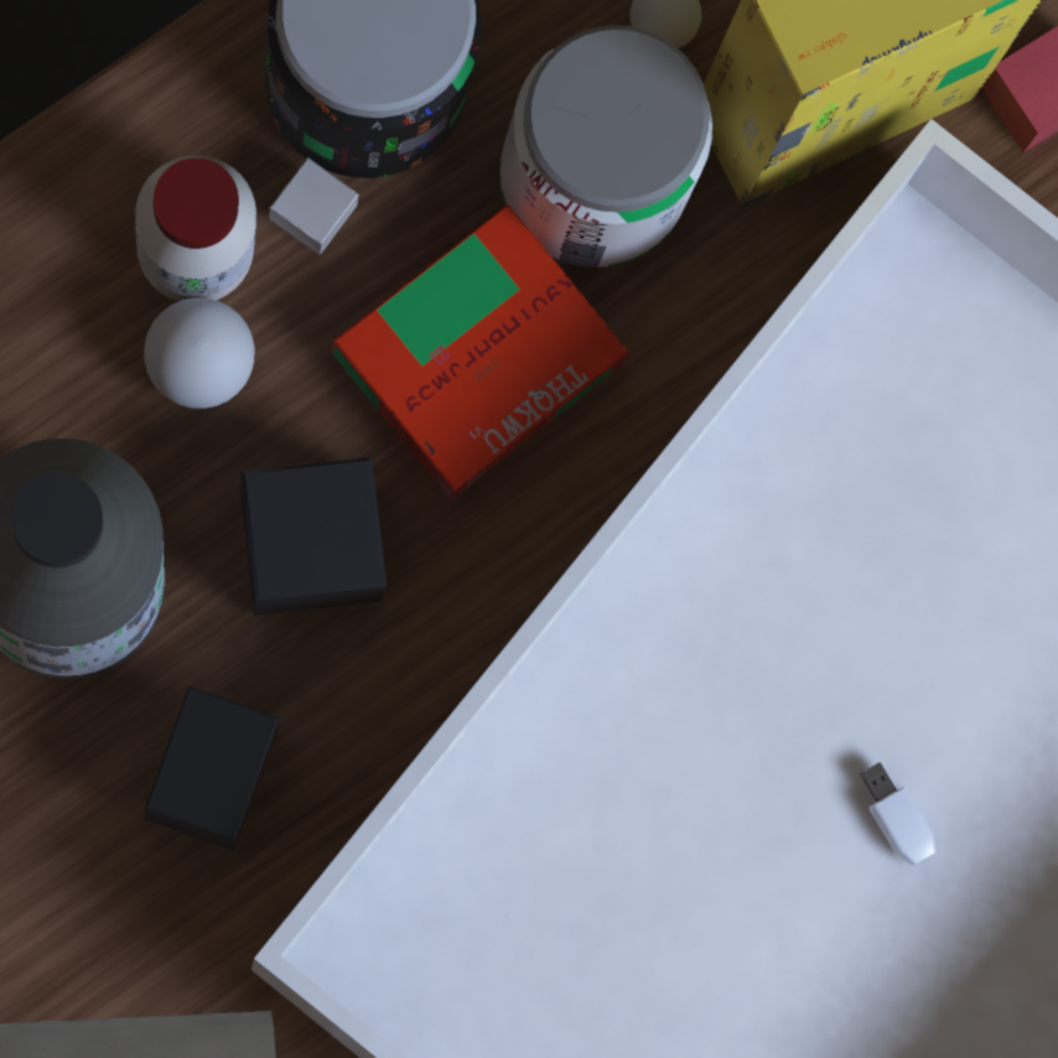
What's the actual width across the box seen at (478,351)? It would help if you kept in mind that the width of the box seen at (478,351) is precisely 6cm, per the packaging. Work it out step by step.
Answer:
Real size: about 6.0 cm (as stated)
No estimate is needed, so the answer is 6.0 cm.
